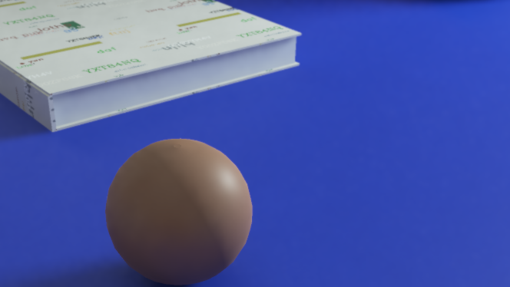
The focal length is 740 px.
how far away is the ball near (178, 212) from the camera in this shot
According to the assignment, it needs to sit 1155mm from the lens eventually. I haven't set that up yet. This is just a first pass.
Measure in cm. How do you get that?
Real span ≈ 4.1 cm
Endpoints: (105, 212), (251, 212)
Apparent span = 251 − 105 = 146 px
Depth = focal length × real span / apparent span = 740 × 4.1 / 146 = 20.8 cm
